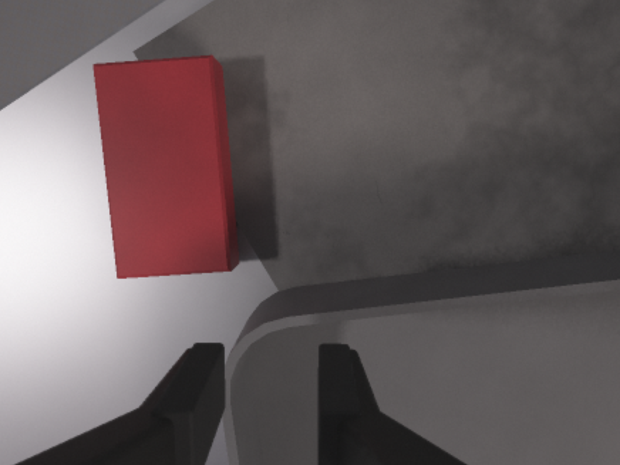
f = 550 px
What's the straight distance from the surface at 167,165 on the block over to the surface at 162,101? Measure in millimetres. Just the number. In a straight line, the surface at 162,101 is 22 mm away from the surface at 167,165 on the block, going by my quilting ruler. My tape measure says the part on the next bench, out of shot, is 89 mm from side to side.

22

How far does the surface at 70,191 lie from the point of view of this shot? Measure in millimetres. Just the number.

221

